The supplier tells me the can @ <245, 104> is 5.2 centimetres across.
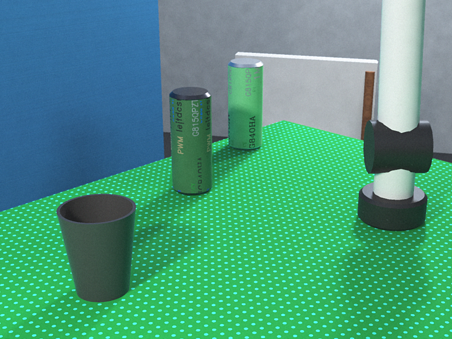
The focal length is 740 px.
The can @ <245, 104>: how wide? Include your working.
True size ≈ 5.2 cm (given)
No estimate is needed, so the answer is 5.2 cm.
